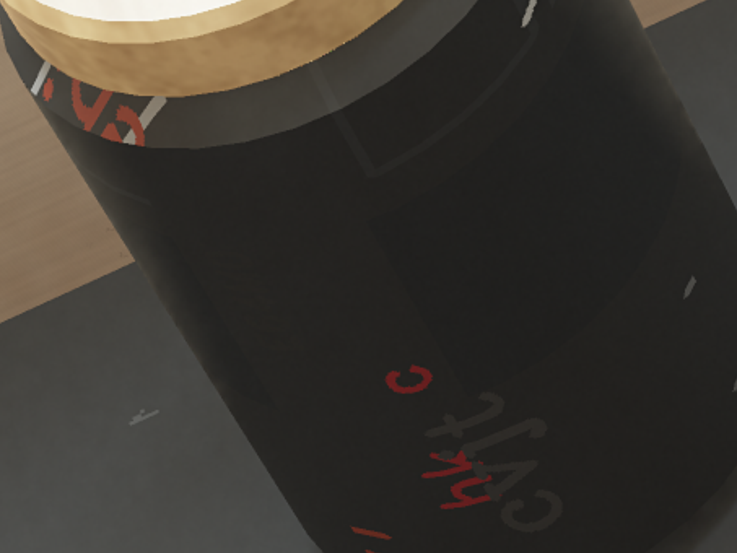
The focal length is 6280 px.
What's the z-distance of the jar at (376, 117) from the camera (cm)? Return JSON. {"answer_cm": 82}
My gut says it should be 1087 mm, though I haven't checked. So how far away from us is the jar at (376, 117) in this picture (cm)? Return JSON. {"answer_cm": 82}
